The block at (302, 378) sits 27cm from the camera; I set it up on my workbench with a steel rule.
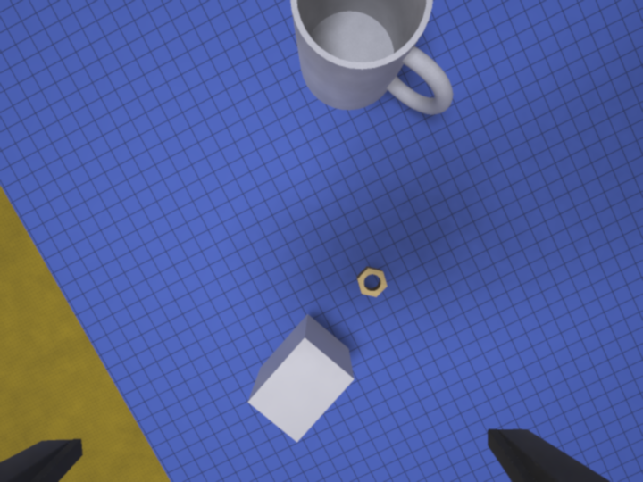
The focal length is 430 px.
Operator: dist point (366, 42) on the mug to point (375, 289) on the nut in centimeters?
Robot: 17.6cm
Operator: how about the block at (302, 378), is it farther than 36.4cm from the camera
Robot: no
